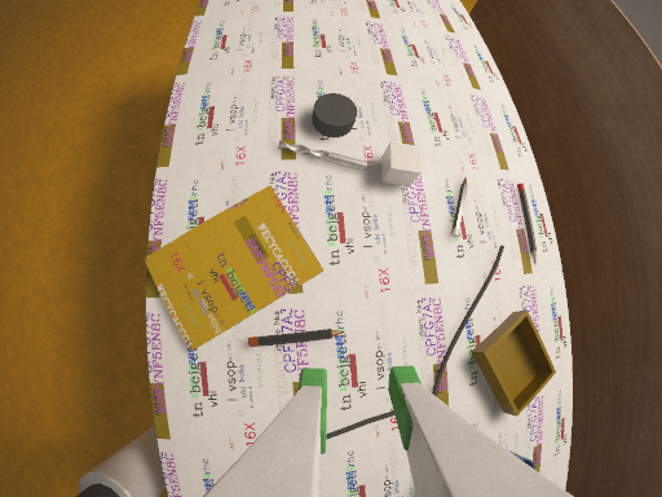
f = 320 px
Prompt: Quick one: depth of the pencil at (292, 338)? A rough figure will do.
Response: About 33 cm.

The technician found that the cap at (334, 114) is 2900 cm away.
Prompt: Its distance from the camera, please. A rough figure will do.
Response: Roughly 38 cm. The 2900 cm figure must have the wrong number or unit.

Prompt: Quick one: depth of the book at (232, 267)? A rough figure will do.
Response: It's 34 cm away.

